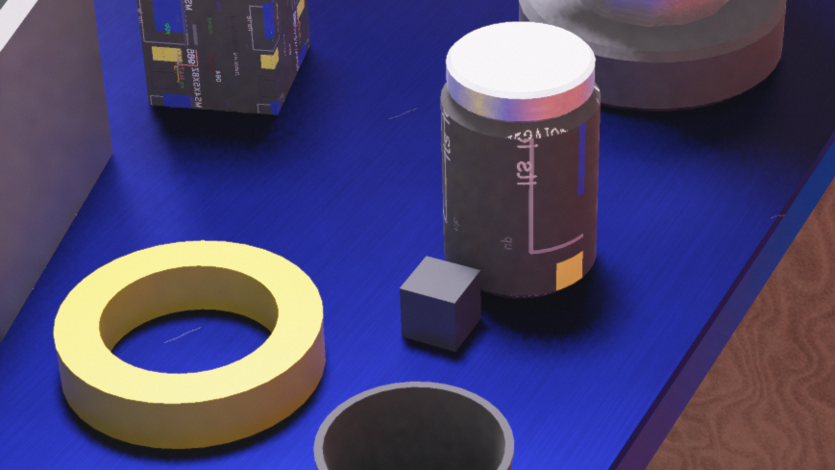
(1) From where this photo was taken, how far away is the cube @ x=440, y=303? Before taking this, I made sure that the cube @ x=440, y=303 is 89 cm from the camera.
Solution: 89 cm
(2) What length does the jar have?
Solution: about 12.1 cm
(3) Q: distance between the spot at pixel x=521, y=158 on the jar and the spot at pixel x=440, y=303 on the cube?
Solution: about 7.1 cm
